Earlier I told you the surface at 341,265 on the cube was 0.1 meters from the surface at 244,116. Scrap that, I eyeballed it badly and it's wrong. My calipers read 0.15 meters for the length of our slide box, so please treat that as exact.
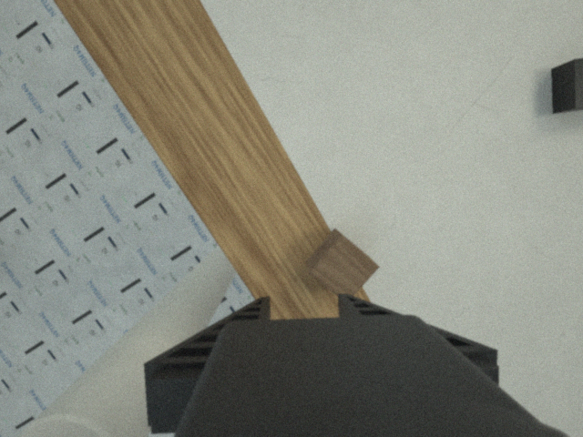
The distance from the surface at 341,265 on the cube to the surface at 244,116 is 0.13 meters.
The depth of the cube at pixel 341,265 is 0.22 meters.
